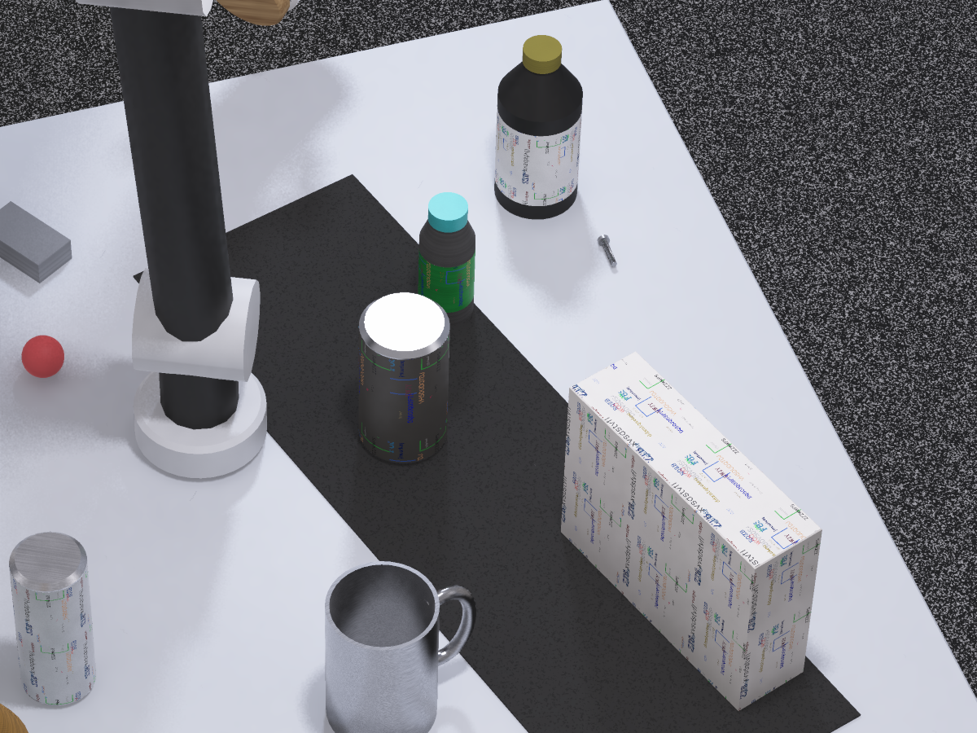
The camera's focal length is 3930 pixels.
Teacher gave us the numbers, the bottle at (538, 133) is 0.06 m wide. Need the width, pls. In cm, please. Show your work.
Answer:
Real size ≈ 6.0 cm (from the question)
So the width is 6.0 cm.
